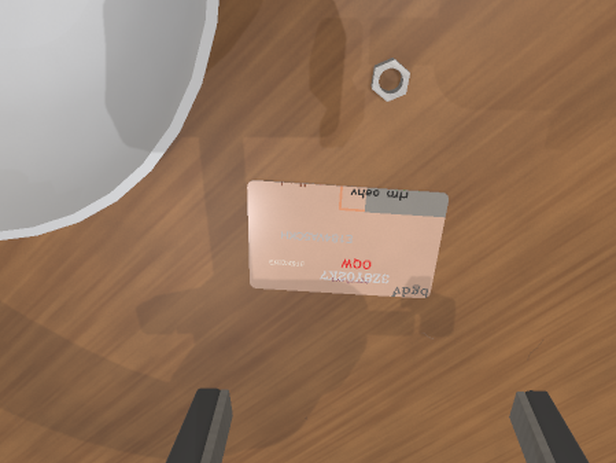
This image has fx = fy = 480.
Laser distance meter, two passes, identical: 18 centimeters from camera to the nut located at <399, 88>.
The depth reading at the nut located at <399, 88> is 18 centimeters.
